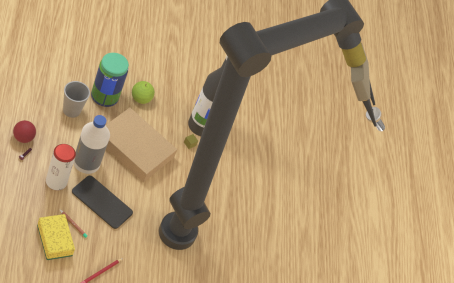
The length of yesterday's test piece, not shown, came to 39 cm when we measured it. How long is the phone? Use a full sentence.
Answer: The overall length of the phone works out to 15 cm.
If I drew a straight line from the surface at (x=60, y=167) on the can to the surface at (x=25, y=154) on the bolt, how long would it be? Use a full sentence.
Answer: Going straight from the surface at (x=60, y=167) on the can to the surface at (x=25, y=154) on the bolt covers 15 cm.
